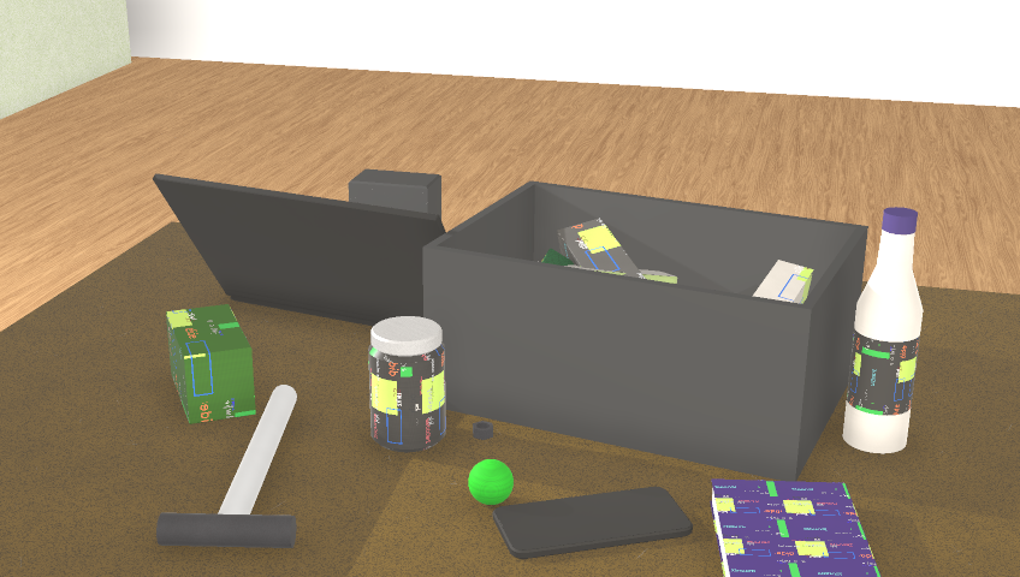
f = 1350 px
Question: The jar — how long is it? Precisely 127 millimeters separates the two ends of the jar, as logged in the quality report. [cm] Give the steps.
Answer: Real span = 12.7 cm (your figure)
So the length is 12.7 cm.
